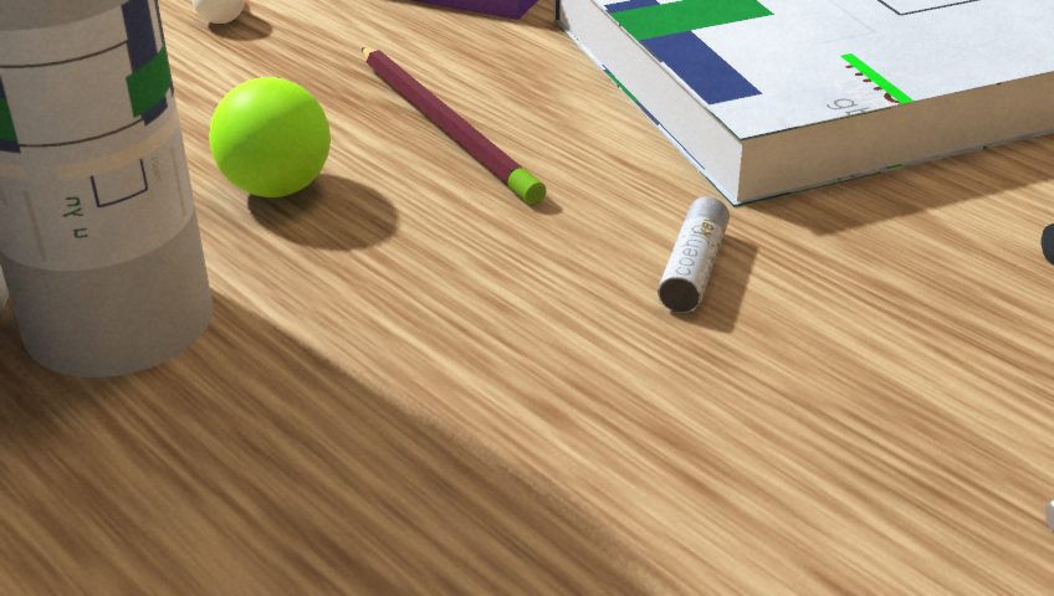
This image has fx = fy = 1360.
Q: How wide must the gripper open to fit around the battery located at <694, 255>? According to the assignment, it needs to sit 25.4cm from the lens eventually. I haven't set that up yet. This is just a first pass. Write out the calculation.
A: Depth ≈ 44.4 cm
Opposite edges: (674, 247), (714, 262)
Span in the image = √((714 − 674)² + (262 − 247)²) = 43 px
Real span = depth × span in the image / focal length = 44.4 × 43 / 1360 = 1.4 cm
